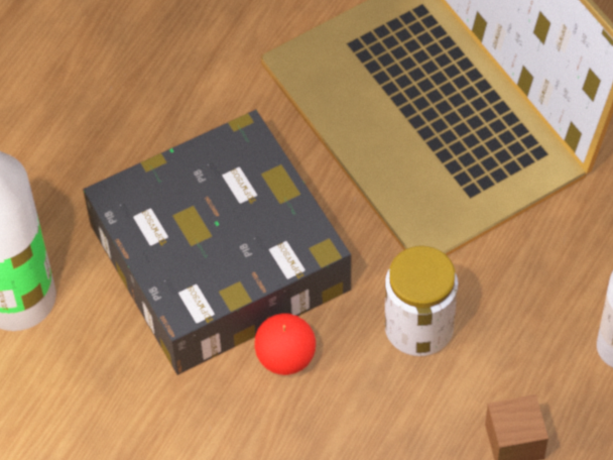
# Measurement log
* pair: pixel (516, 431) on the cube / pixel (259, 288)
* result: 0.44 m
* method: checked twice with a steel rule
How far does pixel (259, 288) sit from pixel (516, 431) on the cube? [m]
0.44 m
